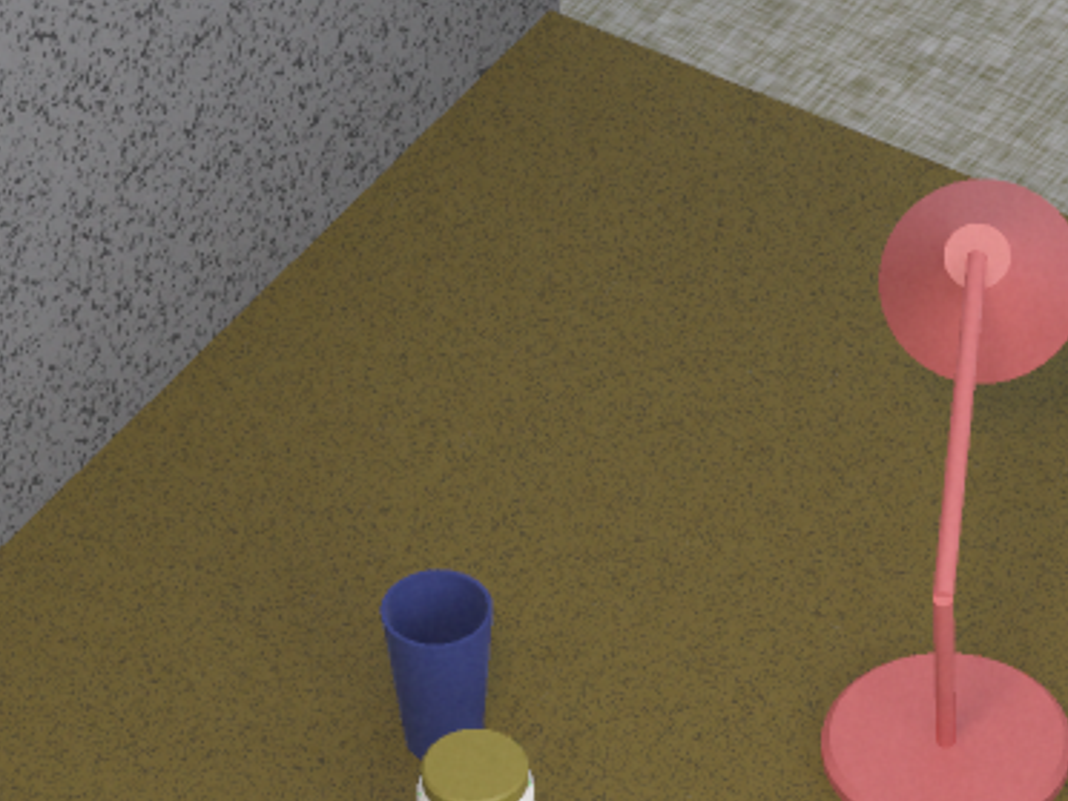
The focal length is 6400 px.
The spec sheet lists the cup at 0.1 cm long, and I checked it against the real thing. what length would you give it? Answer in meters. 0.1 cm can't be right. It looks like about 0.1 m.
